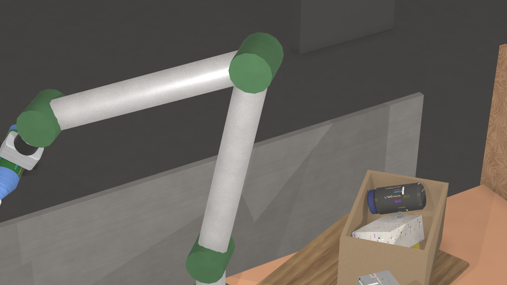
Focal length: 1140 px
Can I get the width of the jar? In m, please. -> 0.06 m or so.
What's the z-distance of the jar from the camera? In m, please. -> The camera is 2.75 m from the jar.
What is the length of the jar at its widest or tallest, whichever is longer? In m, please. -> 0.14 m, roughly.
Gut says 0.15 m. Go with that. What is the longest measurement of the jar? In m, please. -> 0.14 m or so.
